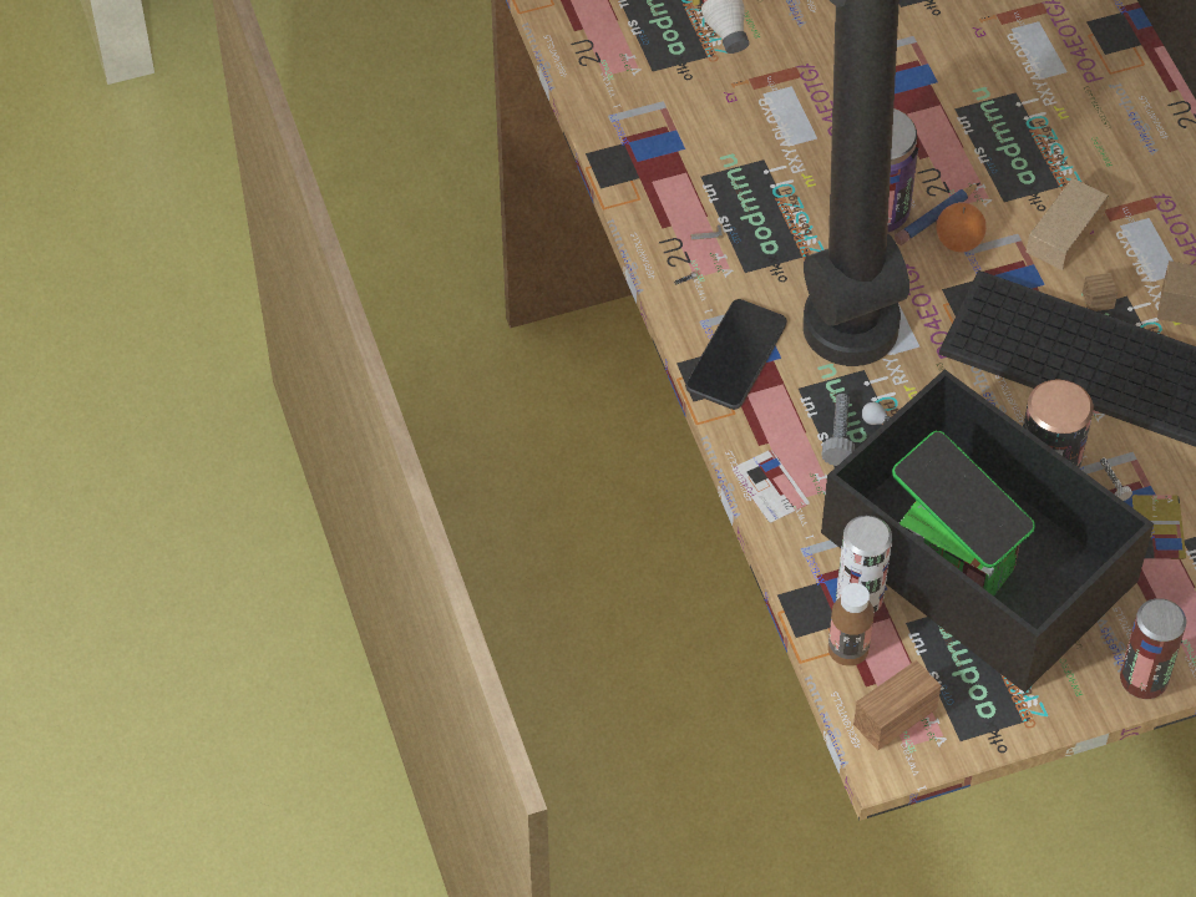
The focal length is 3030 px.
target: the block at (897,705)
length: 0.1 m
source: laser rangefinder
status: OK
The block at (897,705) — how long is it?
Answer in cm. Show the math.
True size ≈ 10.0 cm (given)
No estimate is needed, so the answer is 10.0 cm.
